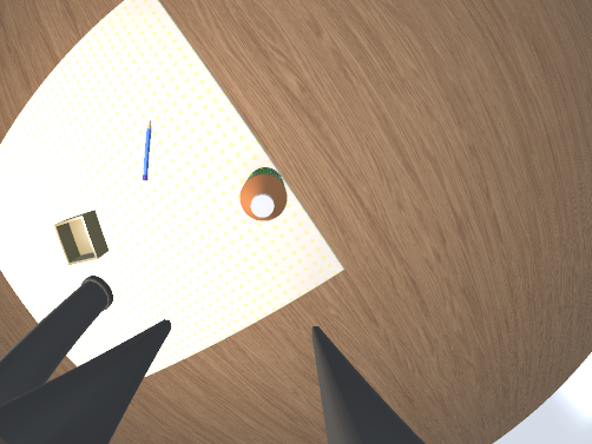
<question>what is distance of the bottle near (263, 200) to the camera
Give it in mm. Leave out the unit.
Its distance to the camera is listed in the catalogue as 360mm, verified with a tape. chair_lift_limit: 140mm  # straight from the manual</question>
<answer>360</answer>
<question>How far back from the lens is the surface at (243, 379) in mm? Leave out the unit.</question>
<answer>1423</answer>
